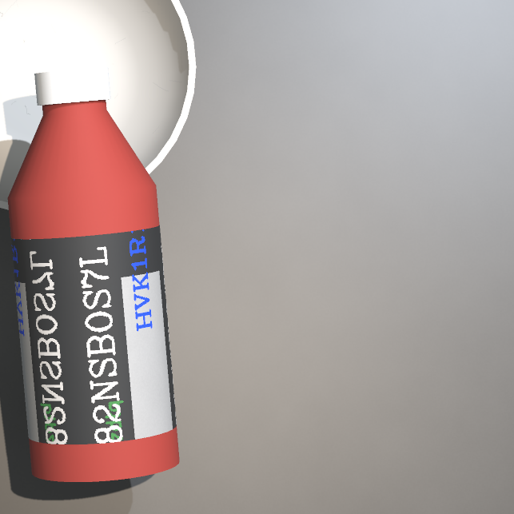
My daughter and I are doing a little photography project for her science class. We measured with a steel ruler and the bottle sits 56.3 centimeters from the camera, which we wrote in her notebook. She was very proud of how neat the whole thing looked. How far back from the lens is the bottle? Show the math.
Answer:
Depth = 56.3 cm (your figure)
So the depth is 56.3 cm.
